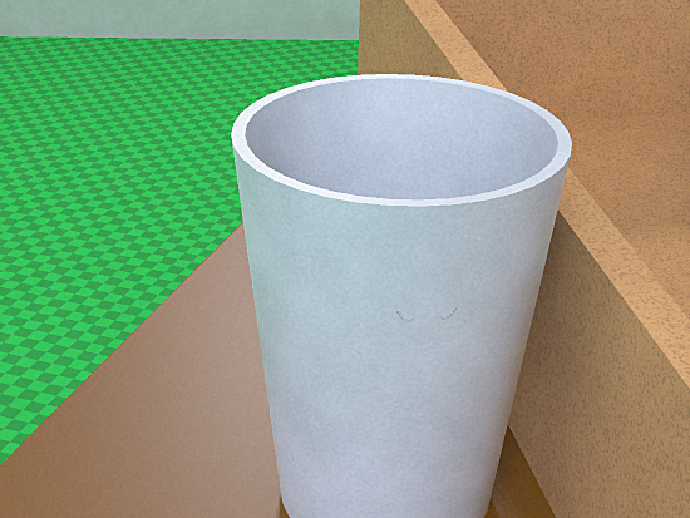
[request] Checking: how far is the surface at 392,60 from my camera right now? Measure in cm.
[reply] 51.4
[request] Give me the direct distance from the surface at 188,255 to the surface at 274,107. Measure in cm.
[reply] 170.9
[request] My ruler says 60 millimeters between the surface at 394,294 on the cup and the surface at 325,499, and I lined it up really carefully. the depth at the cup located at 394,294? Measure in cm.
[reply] 28.6
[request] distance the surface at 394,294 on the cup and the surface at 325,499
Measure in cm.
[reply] 6
